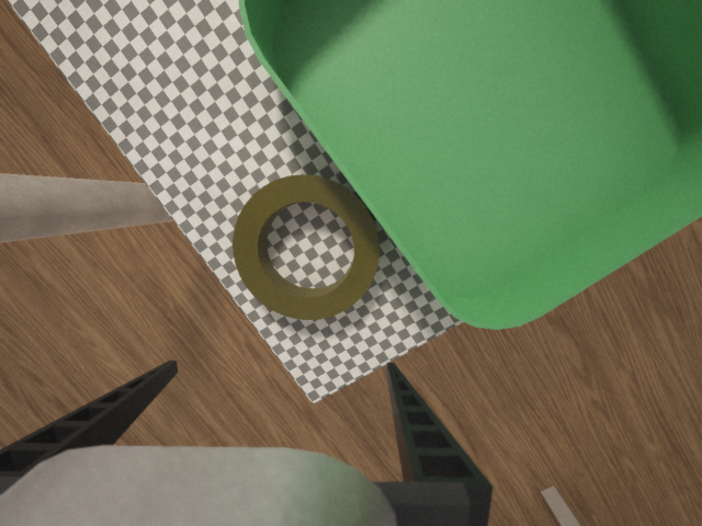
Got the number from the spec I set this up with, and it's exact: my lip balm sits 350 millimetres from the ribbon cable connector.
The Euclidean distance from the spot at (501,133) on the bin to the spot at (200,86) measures 236 millimetres.
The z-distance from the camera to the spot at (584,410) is 1218 millimetres.
